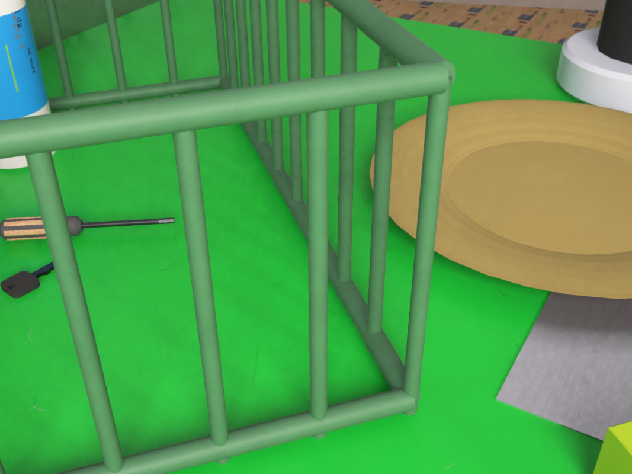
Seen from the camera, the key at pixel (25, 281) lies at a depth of 0.433 m.
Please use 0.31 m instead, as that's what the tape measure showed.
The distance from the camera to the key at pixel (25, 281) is 0.31 m.
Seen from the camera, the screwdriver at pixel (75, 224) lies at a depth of 0.337 m.
